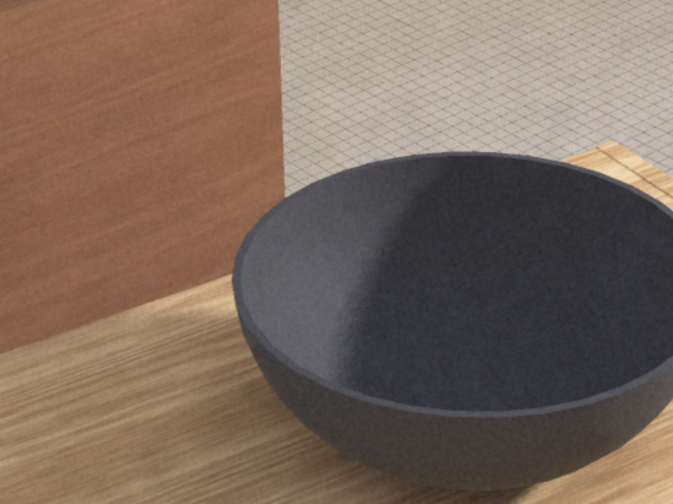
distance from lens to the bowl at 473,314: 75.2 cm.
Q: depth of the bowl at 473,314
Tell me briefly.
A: Depth: 75.2 cm.
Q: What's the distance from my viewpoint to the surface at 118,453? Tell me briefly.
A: The depth is 70.3 cm.
